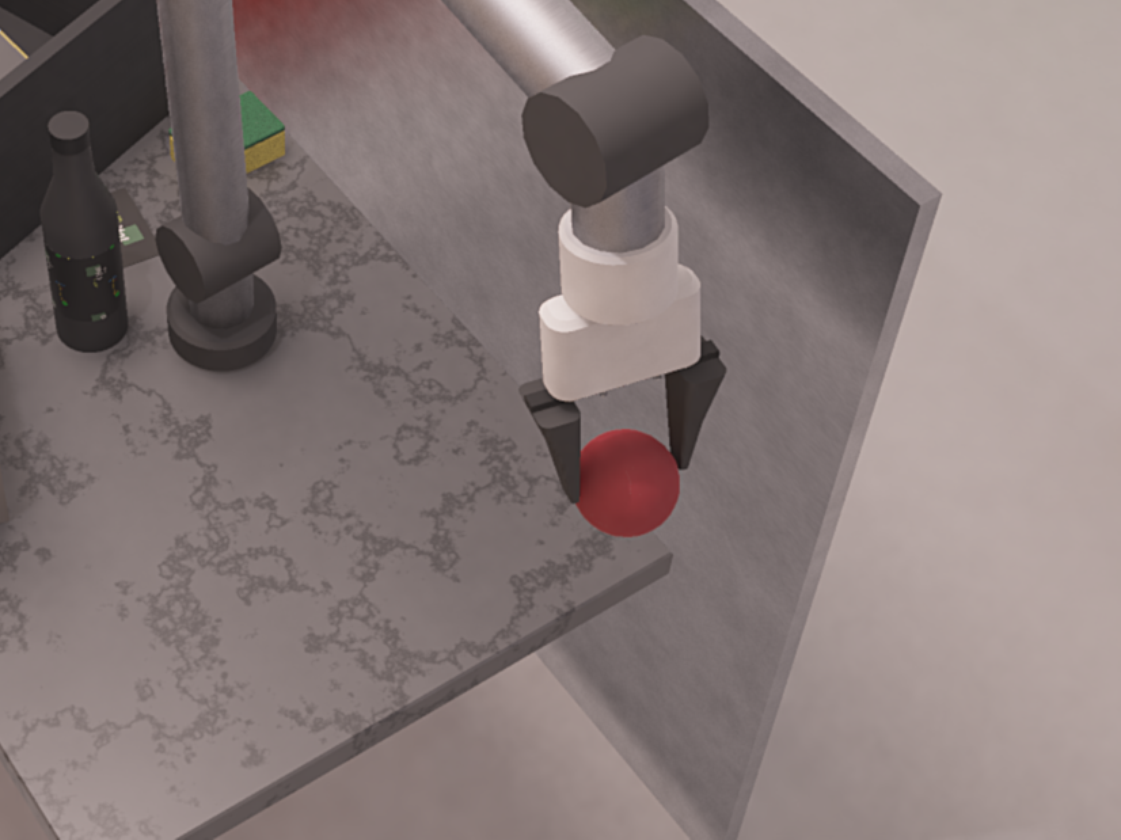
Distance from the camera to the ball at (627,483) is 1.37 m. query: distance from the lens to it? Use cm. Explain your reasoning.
Distance from the camera = 137.0 cm (as stated)
Answer: 137.0 cm
